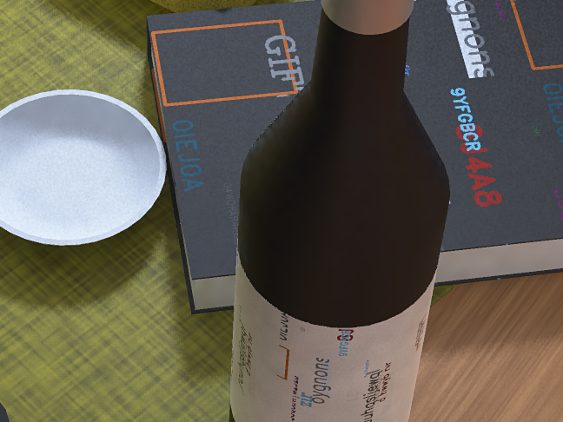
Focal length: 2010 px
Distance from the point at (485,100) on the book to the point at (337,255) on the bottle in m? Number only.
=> 0.28
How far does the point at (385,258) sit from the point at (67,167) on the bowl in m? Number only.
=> 0.289
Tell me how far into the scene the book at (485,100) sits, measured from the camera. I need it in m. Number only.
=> 0.96
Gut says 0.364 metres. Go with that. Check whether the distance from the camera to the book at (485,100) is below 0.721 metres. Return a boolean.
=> false
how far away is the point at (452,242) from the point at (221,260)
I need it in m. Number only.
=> 0.105
